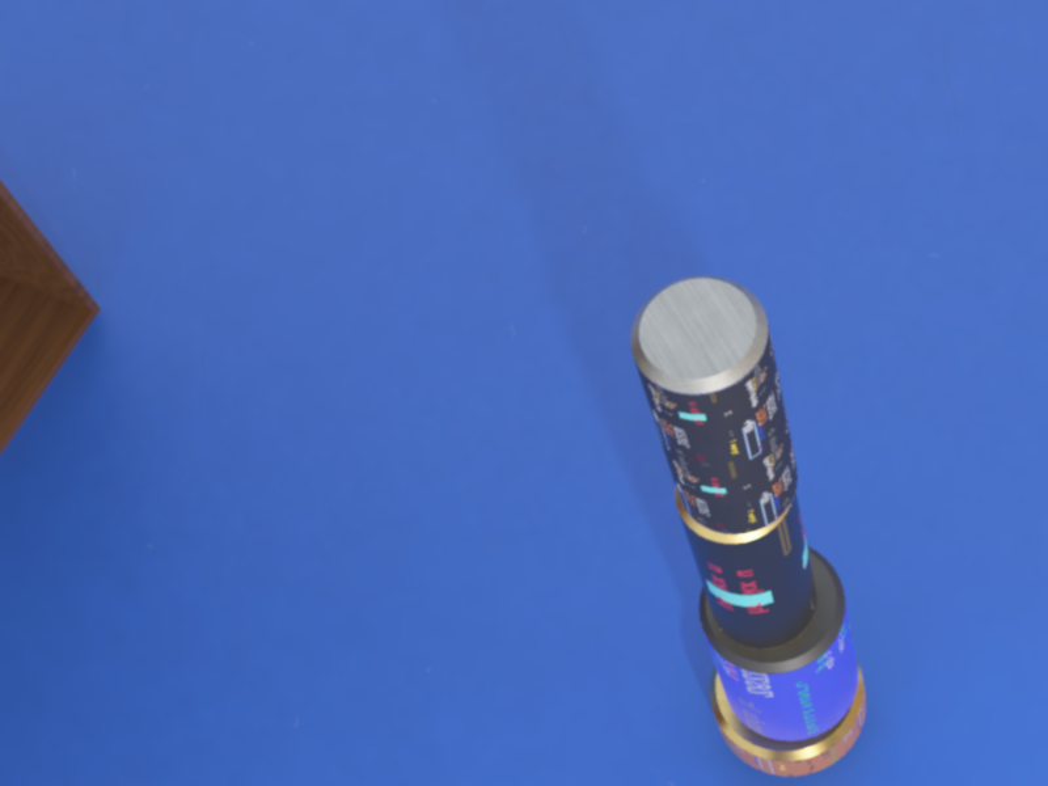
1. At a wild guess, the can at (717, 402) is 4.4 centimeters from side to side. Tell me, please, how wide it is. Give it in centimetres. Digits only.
5.2
